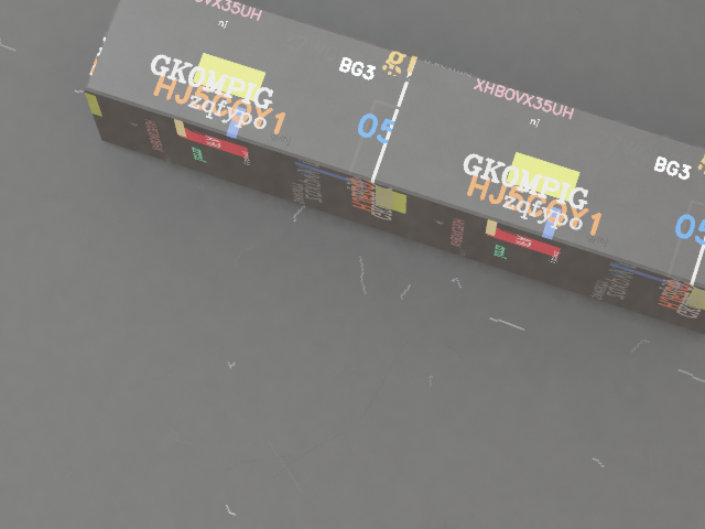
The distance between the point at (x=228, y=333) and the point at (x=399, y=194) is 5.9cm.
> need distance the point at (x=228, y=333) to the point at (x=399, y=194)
I get 5.9cm.
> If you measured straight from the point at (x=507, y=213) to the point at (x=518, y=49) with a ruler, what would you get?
It comes to 6.6cm.
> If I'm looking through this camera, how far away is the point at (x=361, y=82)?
53.5cm from the camera.
